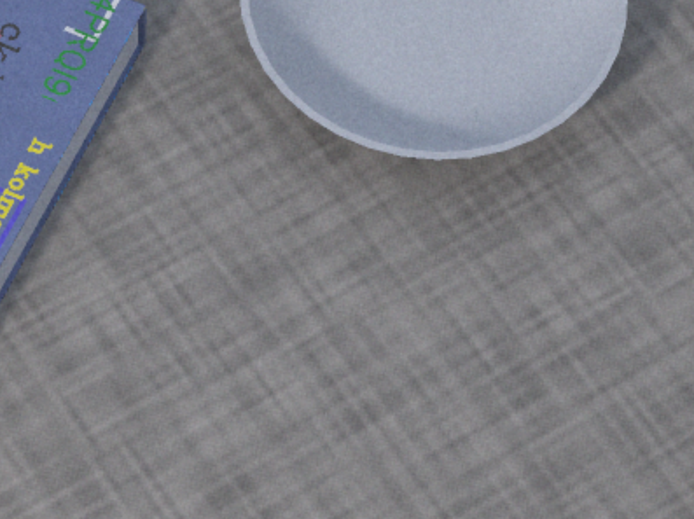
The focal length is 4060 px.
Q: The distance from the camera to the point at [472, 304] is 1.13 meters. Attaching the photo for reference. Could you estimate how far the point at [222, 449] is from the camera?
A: 1.1 meters
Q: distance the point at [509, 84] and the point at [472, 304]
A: 0.07 meters
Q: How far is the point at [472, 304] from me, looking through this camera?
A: 1.13 meters
